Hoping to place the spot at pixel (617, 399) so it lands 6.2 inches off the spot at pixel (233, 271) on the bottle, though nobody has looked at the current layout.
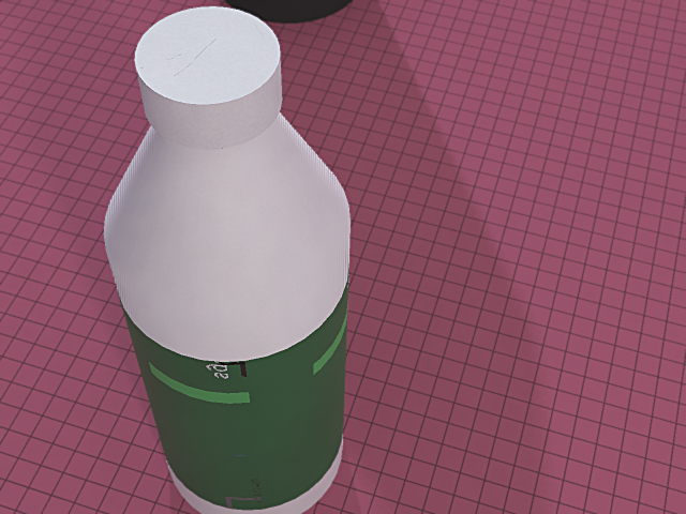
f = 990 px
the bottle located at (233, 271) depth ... 8.9 inches
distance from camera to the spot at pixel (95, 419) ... 13.9 inches
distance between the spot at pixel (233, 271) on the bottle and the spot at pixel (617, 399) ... 7.6 inches
